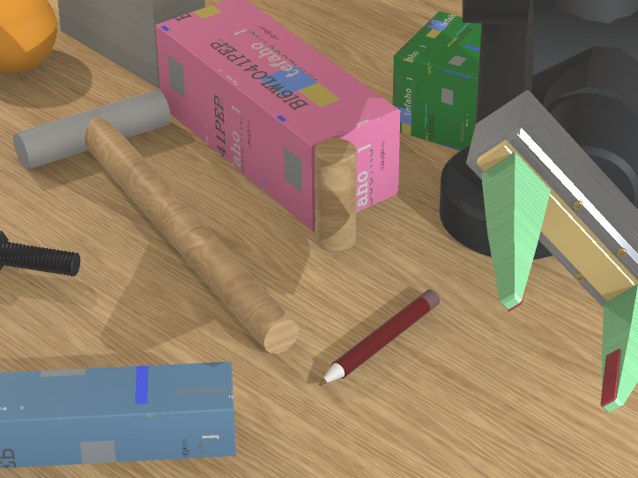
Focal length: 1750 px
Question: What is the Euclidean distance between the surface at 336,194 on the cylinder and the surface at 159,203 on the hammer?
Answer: Measured point to point, the surface at 336,194 on the cylinder and the surface at 159,203 on the hammer are 0.122 meters apart.

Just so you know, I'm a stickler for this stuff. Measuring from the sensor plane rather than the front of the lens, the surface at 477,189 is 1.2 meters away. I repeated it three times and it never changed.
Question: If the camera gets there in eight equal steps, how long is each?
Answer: Going by the figure you gave, it's 0.15 meters.

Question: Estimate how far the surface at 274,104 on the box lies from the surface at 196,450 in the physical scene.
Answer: The surface at 274,104 on the box and the surface at 196,450 are 0.286 meters apart.

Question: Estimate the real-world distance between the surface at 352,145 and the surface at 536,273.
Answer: The surface at 352,145 and the surface at 536,273 are 0.152 meters apart.

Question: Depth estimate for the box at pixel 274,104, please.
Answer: The box at pixel 274,104 has a depth from the camera of 1.22 meters.

